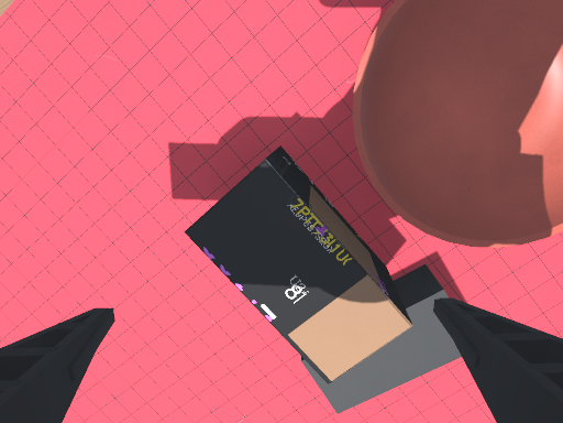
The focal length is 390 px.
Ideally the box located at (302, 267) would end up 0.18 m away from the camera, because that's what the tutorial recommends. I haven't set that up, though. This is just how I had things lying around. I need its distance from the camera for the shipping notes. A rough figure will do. 0.14 m
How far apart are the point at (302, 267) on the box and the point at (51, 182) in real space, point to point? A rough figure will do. 0.15 m
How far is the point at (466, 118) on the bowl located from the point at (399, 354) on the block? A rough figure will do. 0.11 m
